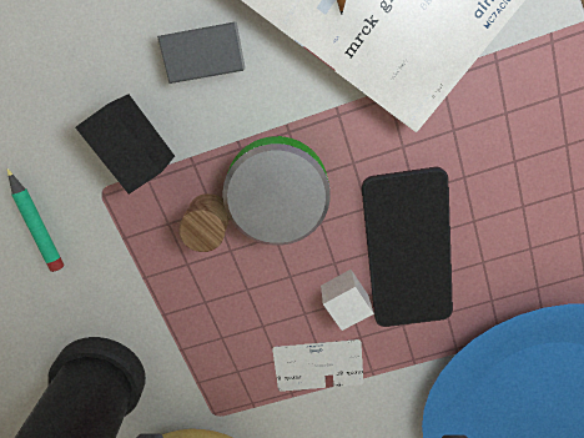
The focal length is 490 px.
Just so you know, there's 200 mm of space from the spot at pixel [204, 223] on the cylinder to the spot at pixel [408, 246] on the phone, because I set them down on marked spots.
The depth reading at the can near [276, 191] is 432 mm.
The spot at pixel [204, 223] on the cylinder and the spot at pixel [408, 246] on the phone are 200 mm apart.
